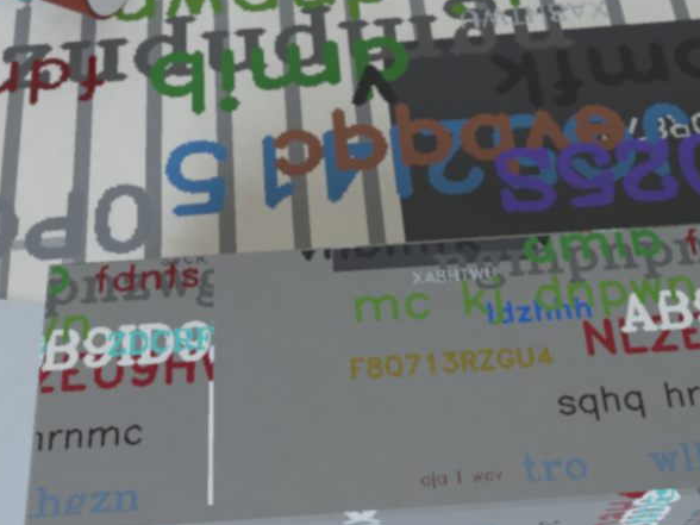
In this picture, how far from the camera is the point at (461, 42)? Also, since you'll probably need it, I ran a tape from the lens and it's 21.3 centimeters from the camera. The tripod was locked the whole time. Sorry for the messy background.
21.3 centimeters
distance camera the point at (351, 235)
19.2 centimeters
